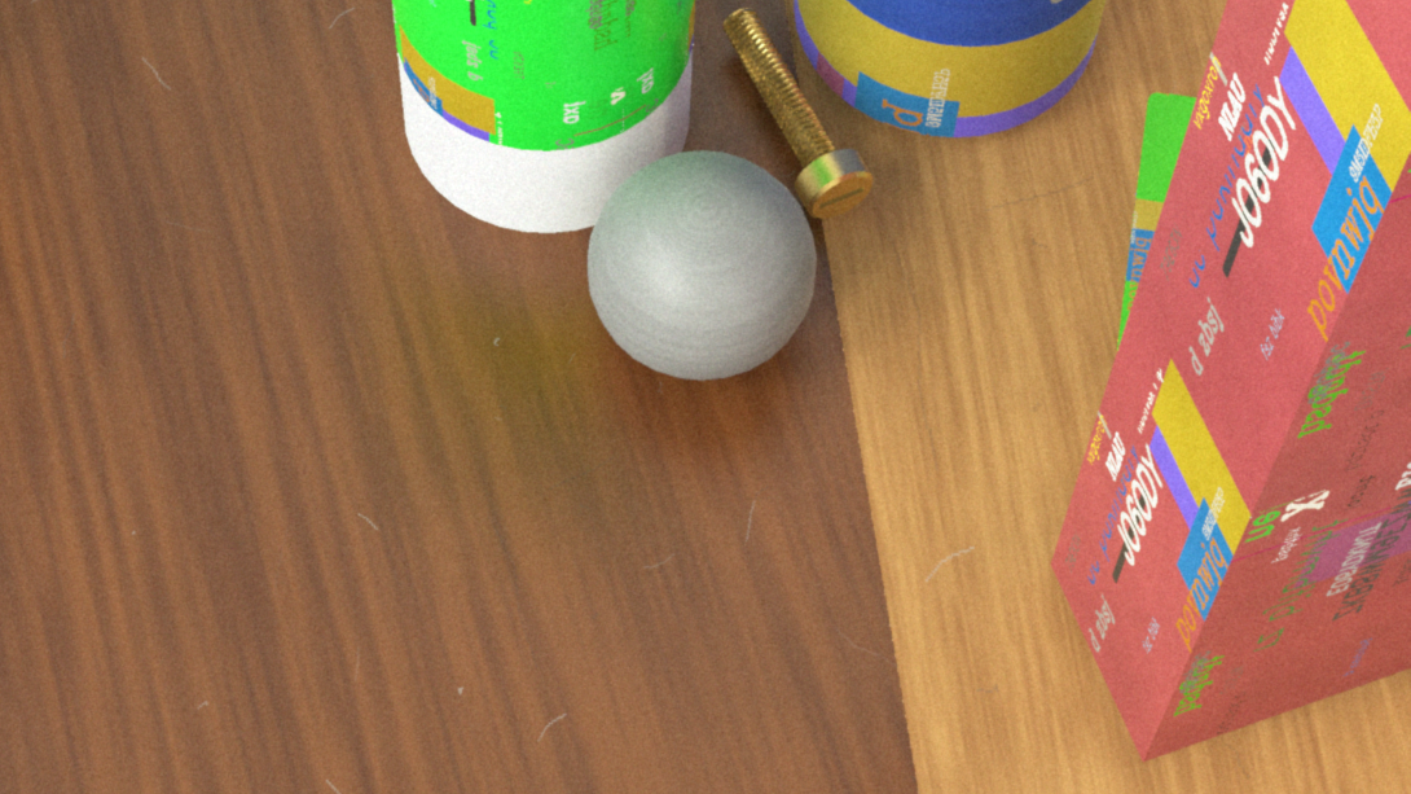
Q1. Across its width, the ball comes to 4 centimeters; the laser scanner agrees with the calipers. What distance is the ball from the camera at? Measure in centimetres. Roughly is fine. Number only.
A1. 52

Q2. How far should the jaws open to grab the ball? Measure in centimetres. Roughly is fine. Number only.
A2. 4

